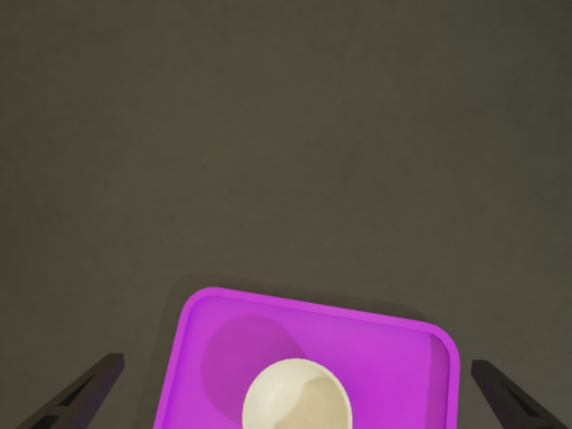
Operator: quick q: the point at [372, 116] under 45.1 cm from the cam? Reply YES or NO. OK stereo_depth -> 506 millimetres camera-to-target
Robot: NO
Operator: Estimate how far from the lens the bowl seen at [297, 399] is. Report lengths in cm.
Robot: 41.7 cm
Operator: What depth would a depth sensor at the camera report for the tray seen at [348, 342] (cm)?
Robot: 43 cm
